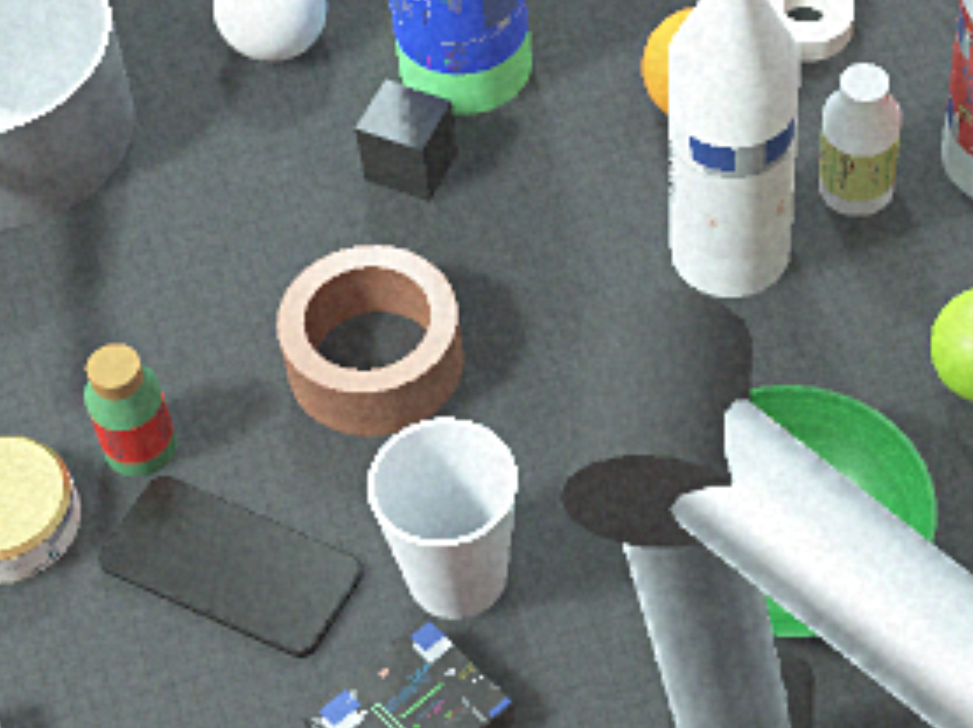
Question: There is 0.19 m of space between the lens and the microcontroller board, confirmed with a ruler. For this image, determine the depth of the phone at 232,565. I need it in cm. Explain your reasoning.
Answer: Physical size: about 6.9 cm
Endpoints: (207, 618), (254, 512)
Size in the image = sqrt((254 - 207)^2 + (618 - 512)^2) = 116 px
Focal length: about 2510 px
Distance = focal length * physical size / size in the image = 2510 * 6.9 / 116 = 149.3 cm
